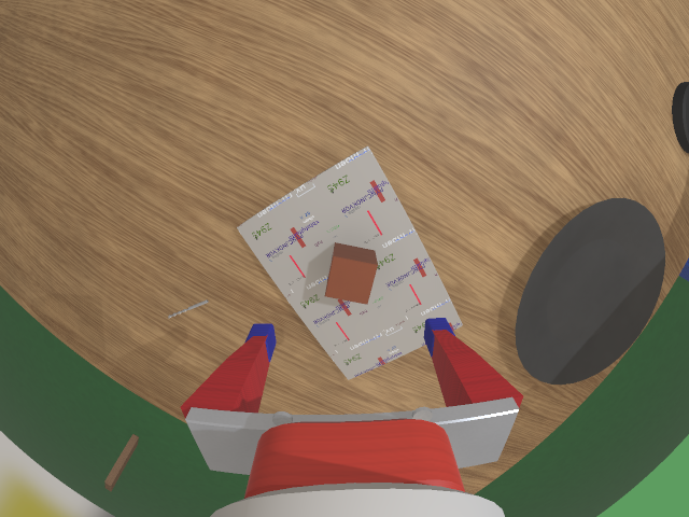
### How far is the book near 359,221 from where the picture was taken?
261 millimetres

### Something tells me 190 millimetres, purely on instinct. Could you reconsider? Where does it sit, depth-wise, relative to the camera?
261 millimetres

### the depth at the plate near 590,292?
287 millimetres

